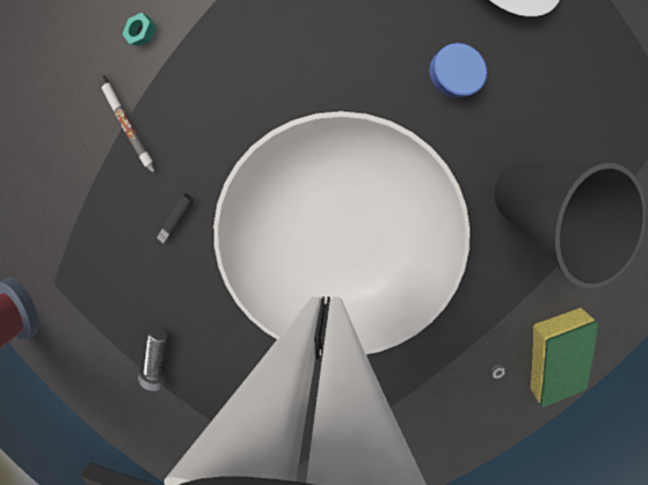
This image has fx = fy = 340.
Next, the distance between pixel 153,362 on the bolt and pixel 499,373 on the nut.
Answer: 36.4cm
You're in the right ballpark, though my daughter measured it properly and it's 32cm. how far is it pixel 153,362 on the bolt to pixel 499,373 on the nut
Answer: 32cm
